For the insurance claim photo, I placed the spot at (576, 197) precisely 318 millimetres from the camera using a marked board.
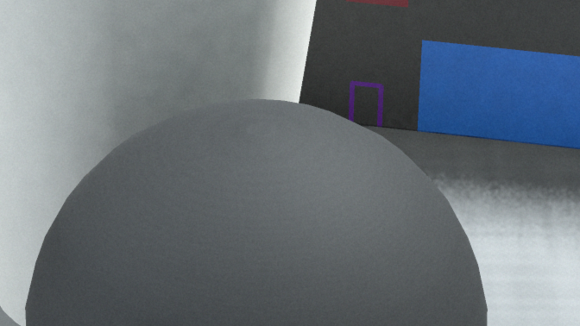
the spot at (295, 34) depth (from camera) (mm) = 268
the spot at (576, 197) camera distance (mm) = 318
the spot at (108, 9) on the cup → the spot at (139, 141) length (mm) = 21
